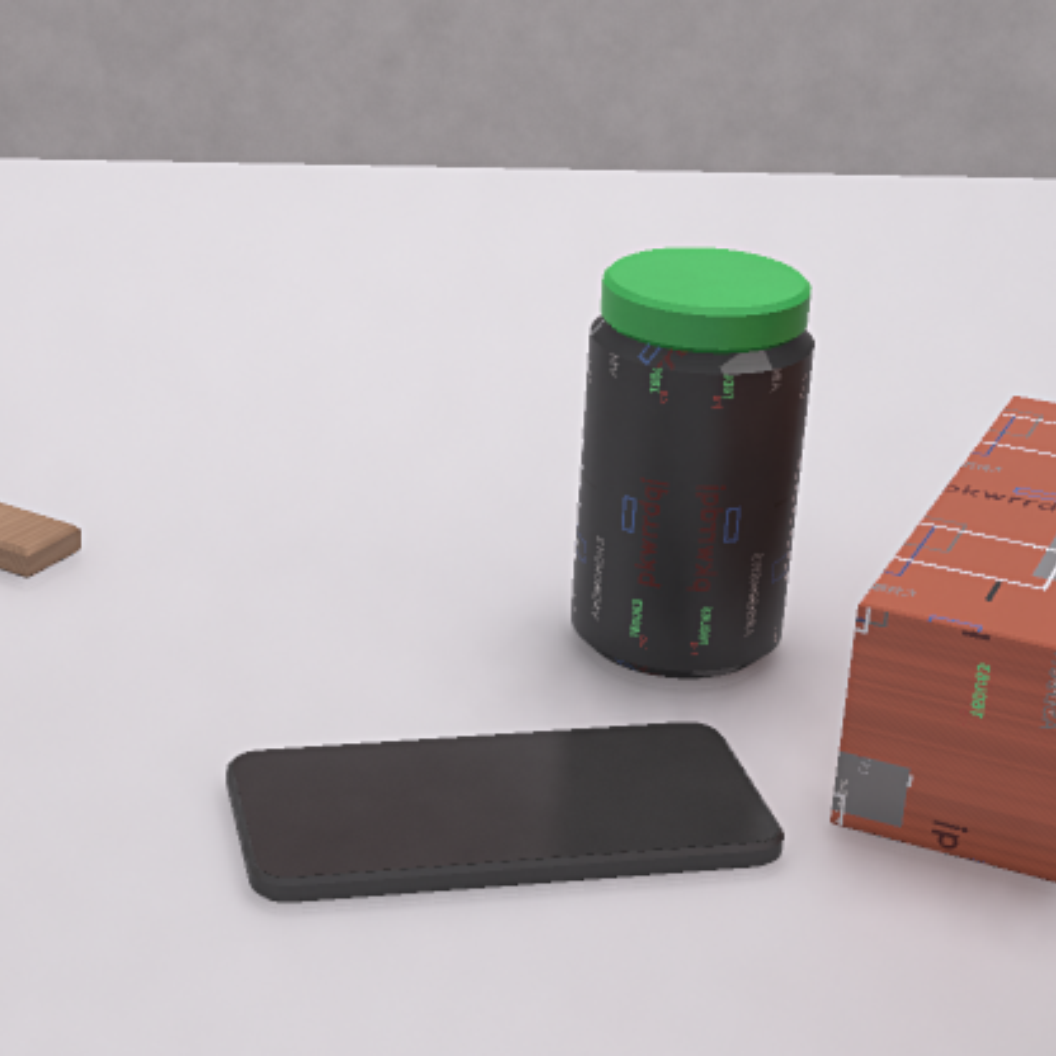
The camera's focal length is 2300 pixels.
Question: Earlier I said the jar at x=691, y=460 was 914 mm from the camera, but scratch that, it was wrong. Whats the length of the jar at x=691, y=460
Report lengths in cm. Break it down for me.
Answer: Depth: about 75.7 cm
Edge pixels: (677, 677), (708, 249)
Apparent size = sqrt((708 - 677)^2 + (677 - 249)^2) = 429 px
Real size = depth * apparent size / focal length = 75.7 * 429 / 2300 = 14.1 cm
